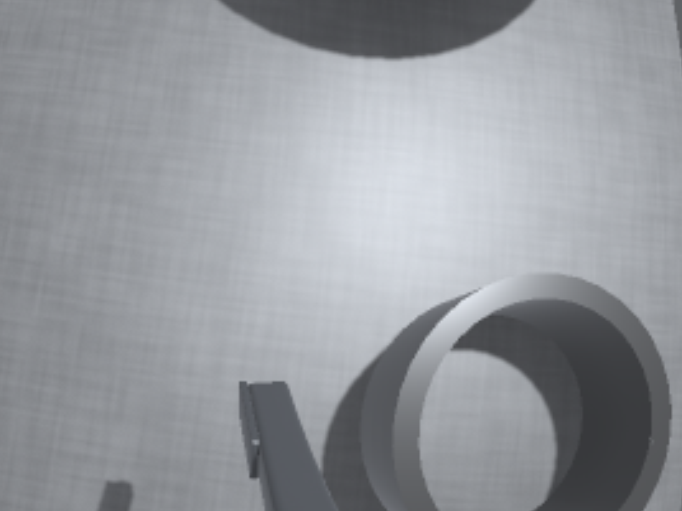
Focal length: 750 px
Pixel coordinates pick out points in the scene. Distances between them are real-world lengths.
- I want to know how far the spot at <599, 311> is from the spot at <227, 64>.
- Close to 6.1 inches.
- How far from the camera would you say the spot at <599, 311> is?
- Estimated at 8.7 inches.
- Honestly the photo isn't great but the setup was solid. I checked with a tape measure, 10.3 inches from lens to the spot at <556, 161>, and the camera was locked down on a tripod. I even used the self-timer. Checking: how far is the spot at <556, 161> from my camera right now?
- It's 10.3 inches, as stated.
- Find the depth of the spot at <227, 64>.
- That's 9.8 inches.
